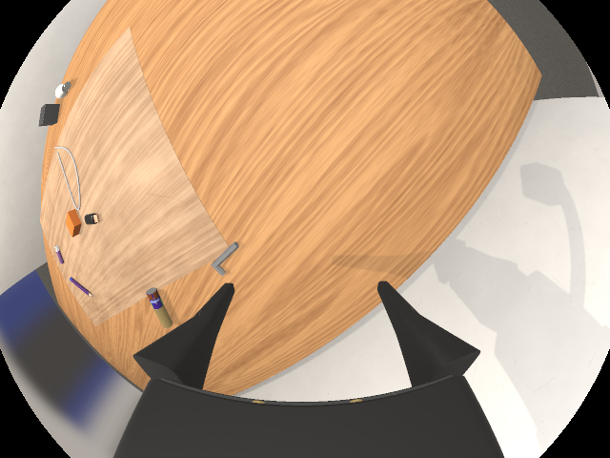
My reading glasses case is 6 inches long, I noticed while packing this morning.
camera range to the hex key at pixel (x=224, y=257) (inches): 8
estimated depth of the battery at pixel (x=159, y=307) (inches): 9
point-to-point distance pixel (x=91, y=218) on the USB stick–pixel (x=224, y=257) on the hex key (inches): 10
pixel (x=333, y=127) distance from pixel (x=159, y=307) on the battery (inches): 12
